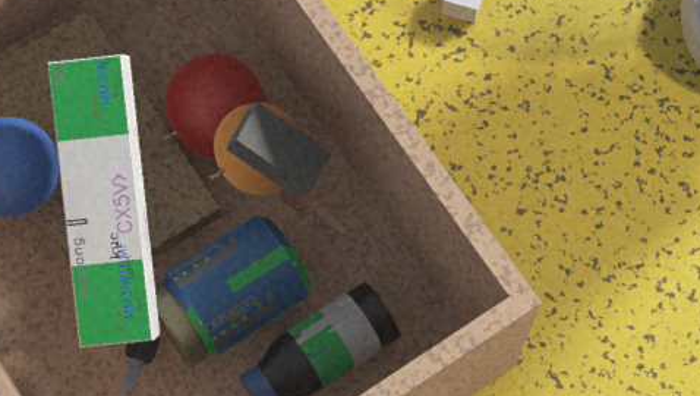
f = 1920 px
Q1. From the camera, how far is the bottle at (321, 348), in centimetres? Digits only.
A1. 124.4

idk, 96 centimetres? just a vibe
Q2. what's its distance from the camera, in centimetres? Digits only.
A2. 124.4

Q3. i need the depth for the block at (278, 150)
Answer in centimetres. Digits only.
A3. 120.3

